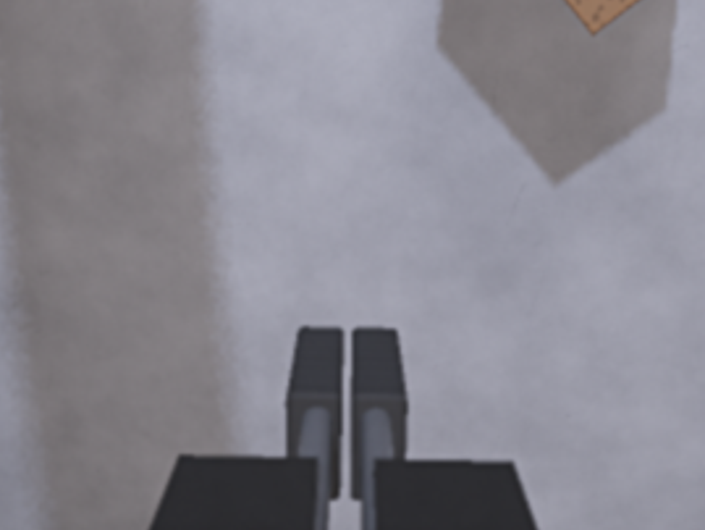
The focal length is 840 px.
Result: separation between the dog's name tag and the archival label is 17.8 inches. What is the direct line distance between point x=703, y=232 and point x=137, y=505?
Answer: 12.3 inches
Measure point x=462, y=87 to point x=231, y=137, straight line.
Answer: 3.8 inches
